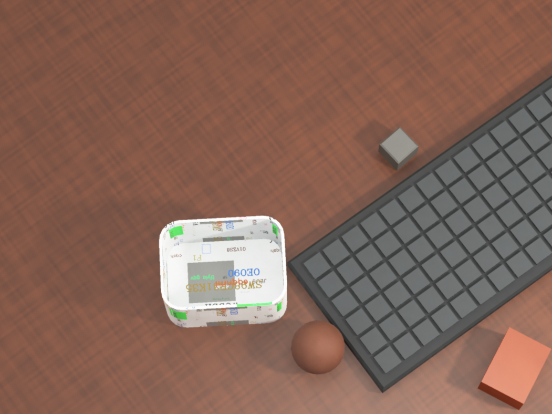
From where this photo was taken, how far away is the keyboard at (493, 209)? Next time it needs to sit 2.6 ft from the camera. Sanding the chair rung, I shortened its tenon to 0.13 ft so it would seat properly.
~5 ft
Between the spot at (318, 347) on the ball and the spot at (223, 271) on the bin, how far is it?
~0.4 ft
